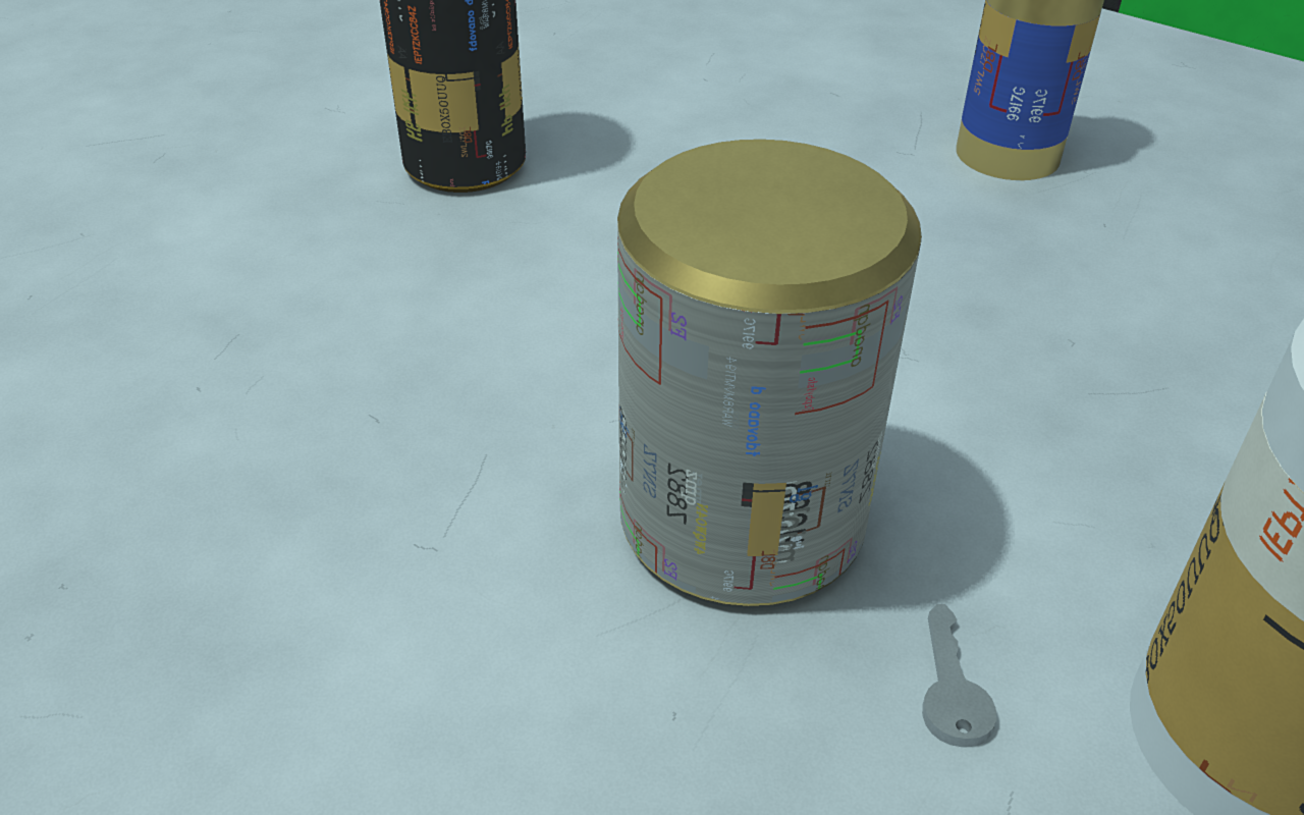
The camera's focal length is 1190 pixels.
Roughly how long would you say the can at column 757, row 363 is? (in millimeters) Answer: The true length of the can at column 757, row 363, not its pixel size, is 125 mm.
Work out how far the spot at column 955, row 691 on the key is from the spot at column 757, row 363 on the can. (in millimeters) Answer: Measured in 3D, the distance from the spot at column 955, row 691 on the key to the spot at column 757, row 363 on the can is 107 mm.
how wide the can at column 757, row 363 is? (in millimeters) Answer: The can at column 757, row 363 has a width of 70 mm.
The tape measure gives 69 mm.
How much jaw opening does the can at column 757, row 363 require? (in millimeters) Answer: Measured across, the can at column 757, row 363 comes to 69 mm.
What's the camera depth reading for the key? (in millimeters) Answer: The range from the camera to the key is 305 mm.
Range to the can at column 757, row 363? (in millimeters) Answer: The can at column 757, row 363 is at a depth of 269 mm.
